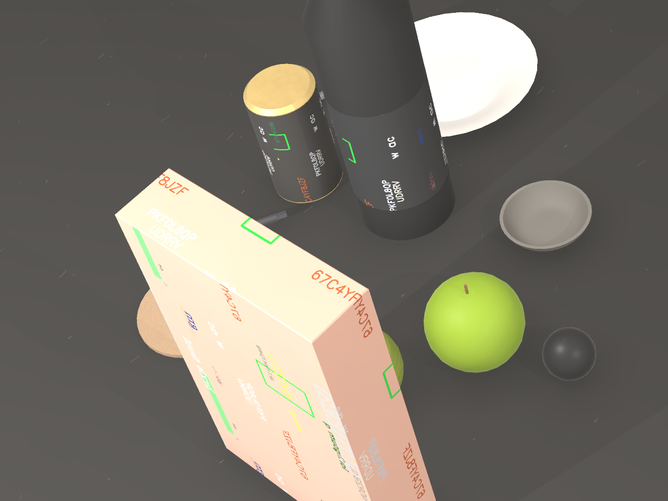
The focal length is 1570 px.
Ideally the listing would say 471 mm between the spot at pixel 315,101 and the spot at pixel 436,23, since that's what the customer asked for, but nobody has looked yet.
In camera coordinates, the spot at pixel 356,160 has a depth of 1344 mm.
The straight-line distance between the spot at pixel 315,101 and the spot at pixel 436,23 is 228 mm.
